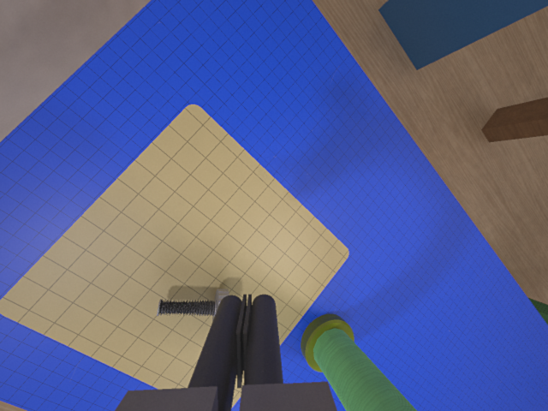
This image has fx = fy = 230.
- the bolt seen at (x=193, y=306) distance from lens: 292 mm
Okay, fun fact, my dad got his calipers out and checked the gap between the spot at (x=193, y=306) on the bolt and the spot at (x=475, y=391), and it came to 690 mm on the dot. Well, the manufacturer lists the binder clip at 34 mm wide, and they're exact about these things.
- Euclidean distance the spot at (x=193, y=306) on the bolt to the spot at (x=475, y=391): 690 mm
